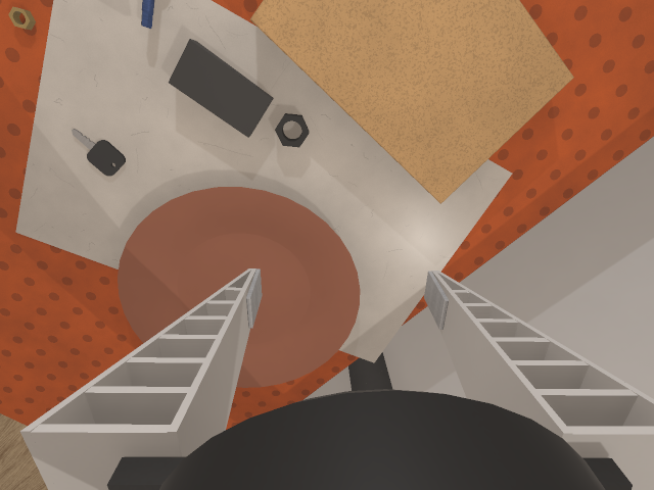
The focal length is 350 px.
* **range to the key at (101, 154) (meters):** 0.313
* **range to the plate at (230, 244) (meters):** 0.356
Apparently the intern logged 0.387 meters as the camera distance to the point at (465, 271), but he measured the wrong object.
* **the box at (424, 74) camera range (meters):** 0.272
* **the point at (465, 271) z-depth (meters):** 0.389
